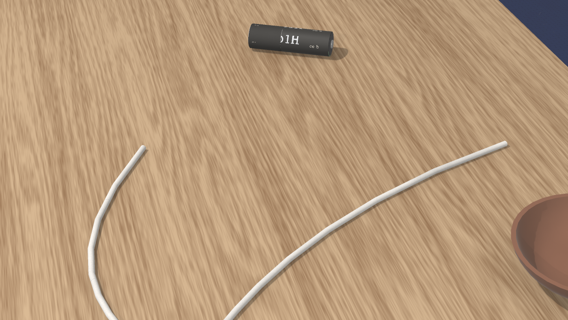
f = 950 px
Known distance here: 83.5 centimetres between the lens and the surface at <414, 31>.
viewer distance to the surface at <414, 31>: 83.5 centimetres
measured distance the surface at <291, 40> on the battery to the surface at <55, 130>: 20.9 centimetres
